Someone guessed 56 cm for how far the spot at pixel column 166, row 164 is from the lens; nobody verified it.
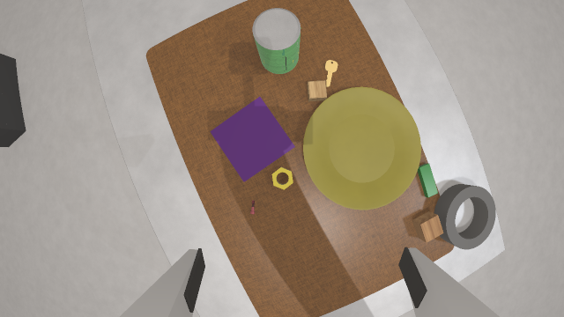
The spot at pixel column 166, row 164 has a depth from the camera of 50 cm.
